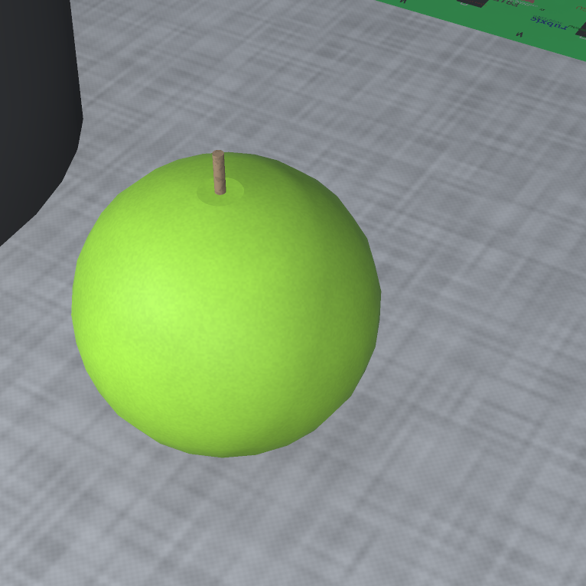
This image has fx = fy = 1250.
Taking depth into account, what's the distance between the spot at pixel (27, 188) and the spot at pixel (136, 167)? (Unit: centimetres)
4 cm.

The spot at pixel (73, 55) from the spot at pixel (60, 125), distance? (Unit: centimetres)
2.6 cm.

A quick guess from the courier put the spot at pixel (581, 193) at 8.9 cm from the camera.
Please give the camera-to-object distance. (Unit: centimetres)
37.6 cm.

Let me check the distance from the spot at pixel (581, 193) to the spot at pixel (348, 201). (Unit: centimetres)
7 cm.

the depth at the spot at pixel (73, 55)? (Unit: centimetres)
38.5 cm.

